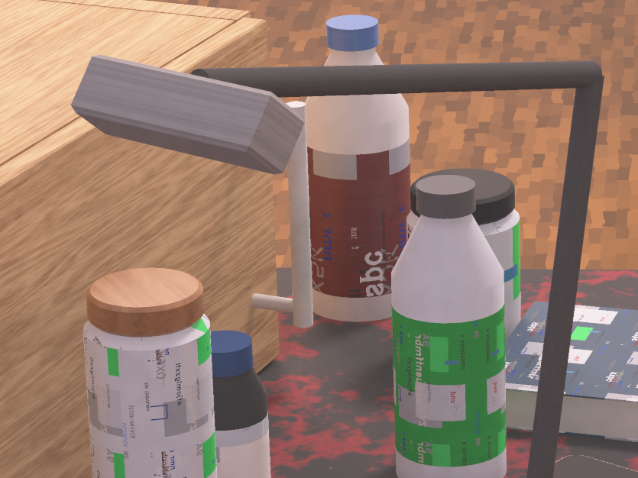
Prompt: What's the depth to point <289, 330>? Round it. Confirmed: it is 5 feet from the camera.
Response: 5 feet

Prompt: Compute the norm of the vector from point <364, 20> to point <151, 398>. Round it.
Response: 1 foot

